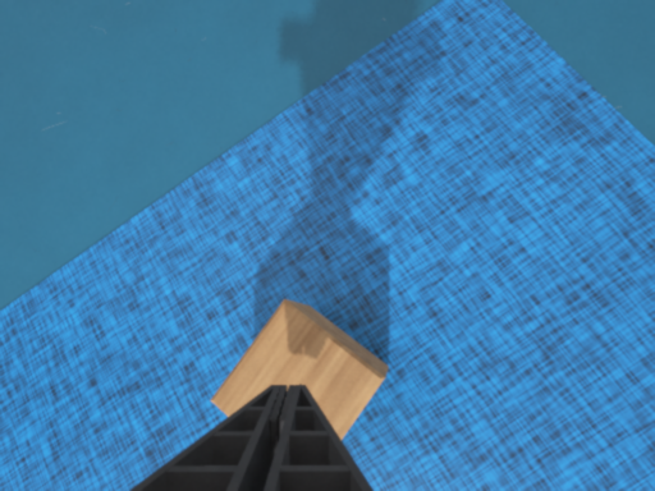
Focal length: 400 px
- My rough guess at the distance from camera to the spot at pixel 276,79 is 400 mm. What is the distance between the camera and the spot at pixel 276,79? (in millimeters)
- 252 mm
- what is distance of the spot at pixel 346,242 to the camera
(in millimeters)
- 220 mm
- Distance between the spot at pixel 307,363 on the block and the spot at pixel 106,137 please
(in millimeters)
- 214 mm
